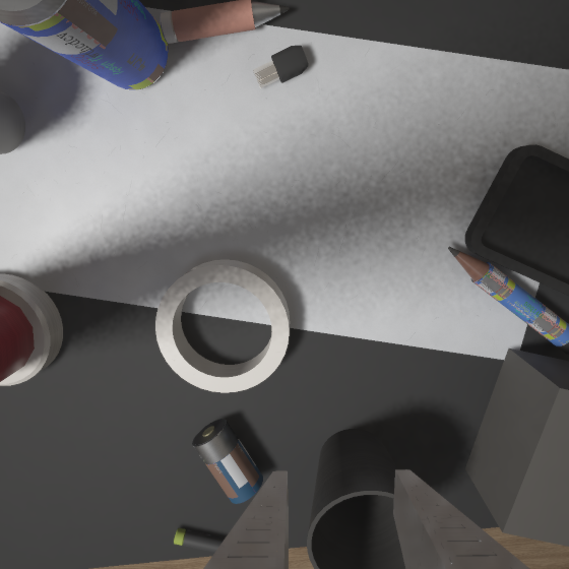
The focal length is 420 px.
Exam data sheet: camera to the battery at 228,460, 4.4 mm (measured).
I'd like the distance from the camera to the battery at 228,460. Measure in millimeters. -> 4.4 mm can't be right. It looks like about 340 mm.
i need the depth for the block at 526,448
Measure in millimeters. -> About 293 mm.
